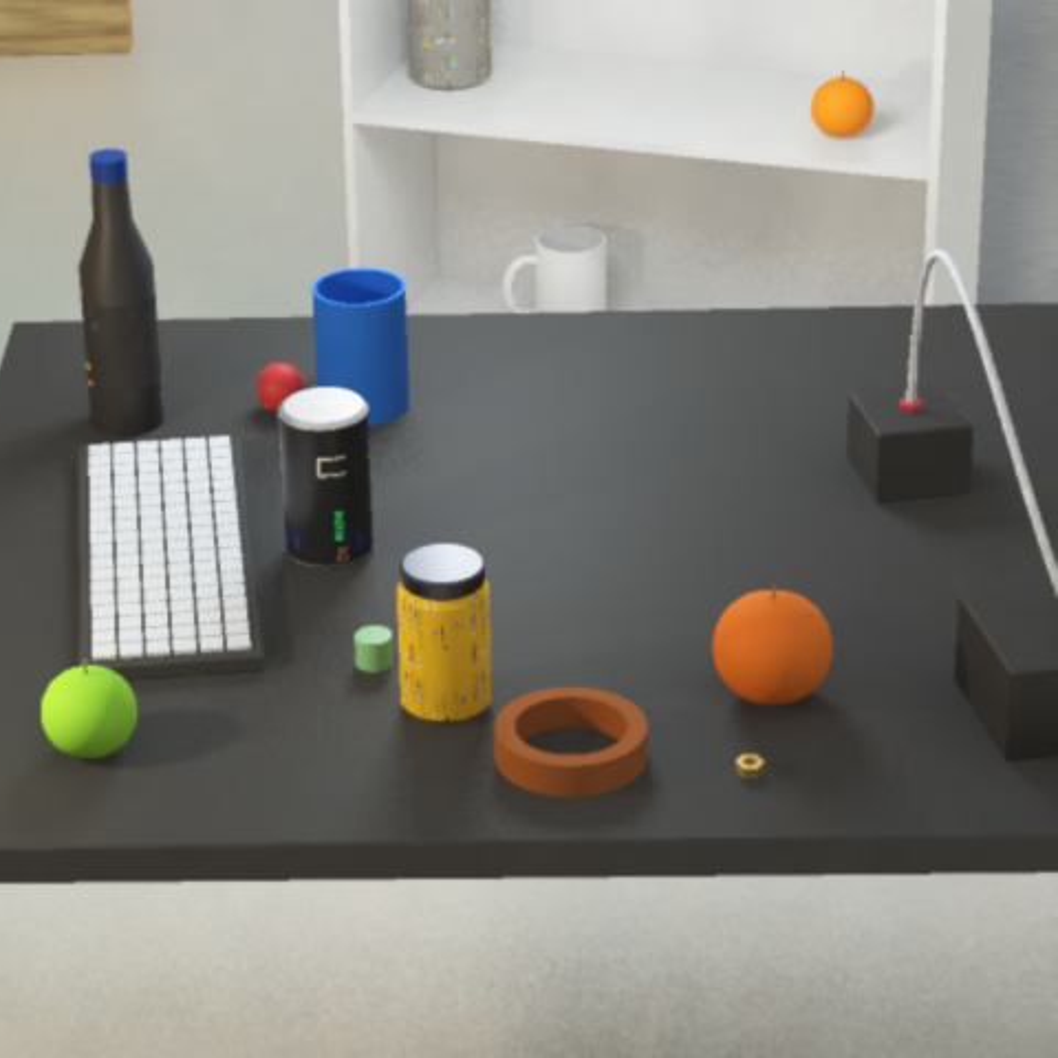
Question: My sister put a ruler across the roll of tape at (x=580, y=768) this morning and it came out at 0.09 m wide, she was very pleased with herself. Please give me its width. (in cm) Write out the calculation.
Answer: Actual size = 9.0 cm (from the question)
So the width is 9.0 cm.
